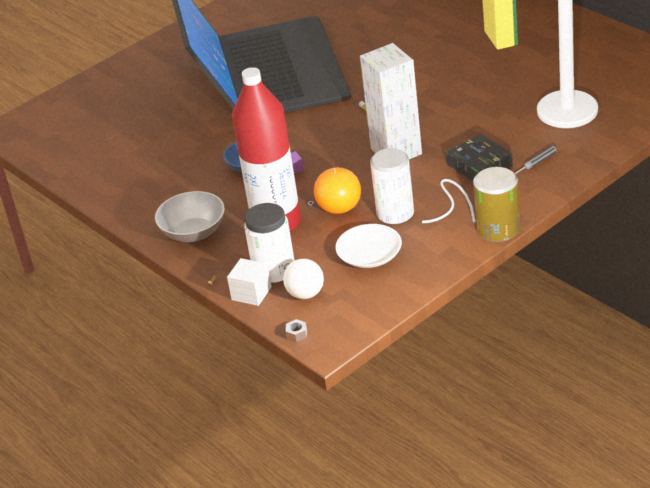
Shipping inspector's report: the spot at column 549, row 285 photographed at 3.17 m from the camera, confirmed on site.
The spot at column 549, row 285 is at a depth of 3.17 m.
